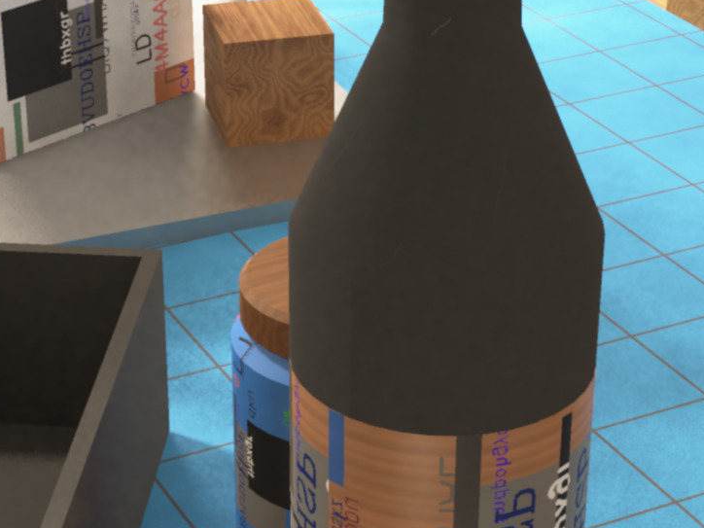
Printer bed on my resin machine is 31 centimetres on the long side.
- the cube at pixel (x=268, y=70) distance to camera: 95 centimetres
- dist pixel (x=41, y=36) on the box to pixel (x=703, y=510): 39 centimetres
